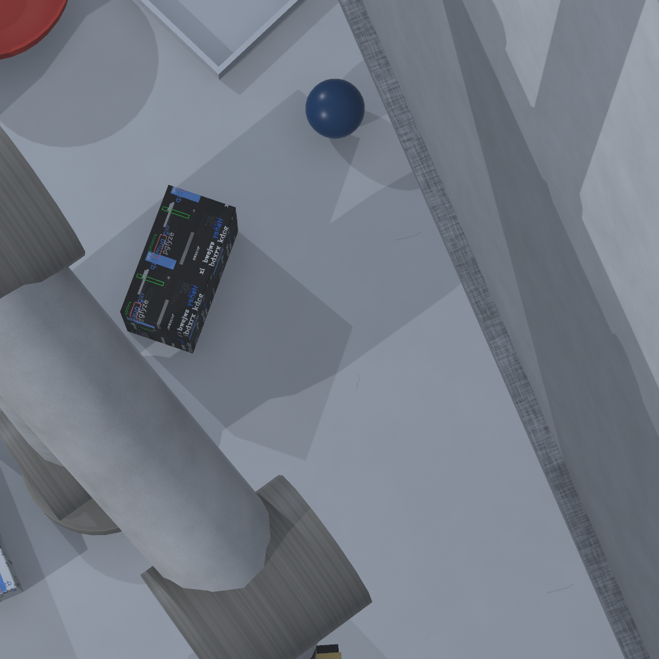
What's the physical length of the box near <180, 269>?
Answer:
Around 0.14 meters long.
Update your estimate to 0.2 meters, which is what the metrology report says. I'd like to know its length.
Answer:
No need to estimate: it's 0.2 meters.
